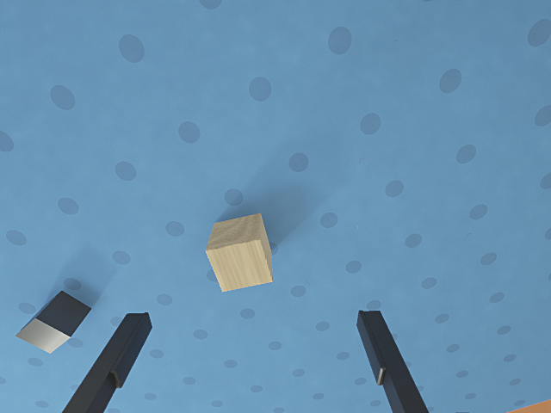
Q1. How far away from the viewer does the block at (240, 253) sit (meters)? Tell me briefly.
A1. 0.187 m or so.

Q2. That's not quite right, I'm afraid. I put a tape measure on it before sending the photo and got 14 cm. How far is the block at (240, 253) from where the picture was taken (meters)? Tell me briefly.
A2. From what you told me, 0.14 m.

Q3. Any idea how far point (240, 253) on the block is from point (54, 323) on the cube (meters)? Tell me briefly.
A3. 0.136 m

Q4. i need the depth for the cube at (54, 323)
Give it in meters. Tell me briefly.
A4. 0.168 m from the camera.

